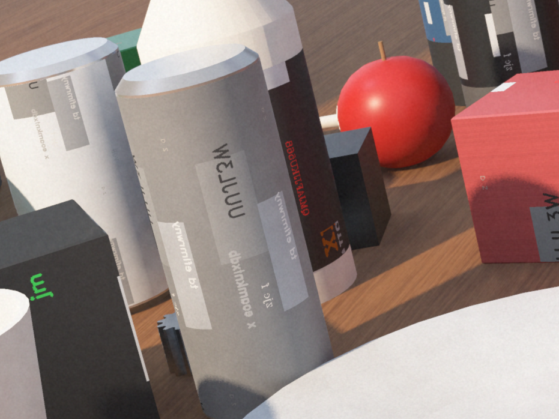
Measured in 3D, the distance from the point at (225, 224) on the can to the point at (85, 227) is 6.2 cm.
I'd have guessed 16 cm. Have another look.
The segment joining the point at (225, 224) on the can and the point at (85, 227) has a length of 6.2 cm.
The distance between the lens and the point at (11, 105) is 73.7 cm.
